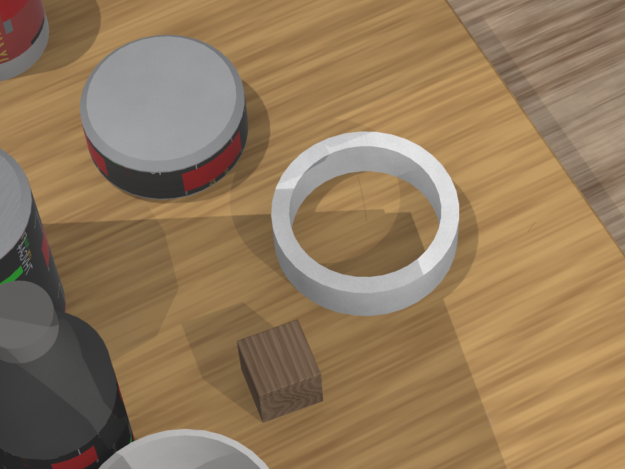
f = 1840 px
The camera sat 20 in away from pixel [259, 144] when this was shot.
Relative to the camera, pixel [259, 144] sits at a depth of 20 in.
